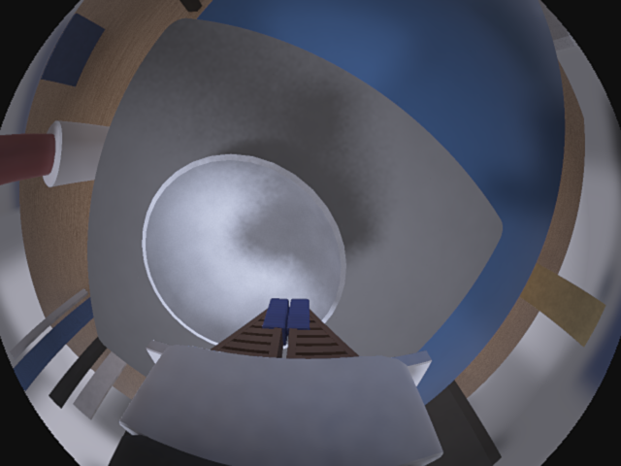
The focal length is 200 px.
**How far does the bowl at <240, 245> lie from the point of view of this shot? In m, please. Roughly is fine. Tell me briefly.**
Somewhere near 0.15 metres.

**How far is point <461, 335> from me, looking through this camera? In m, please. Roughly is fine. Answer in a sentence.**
I'd say 0.21 metres.

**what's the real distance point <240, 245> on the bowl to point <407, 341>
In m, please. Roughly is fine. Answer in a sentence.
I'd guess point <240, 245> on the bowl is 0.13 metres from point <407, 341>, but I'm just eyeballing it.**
It's about 0.21 metres.

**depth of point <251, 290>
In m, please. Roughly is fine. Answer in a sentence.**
It's 0.16 metres away.

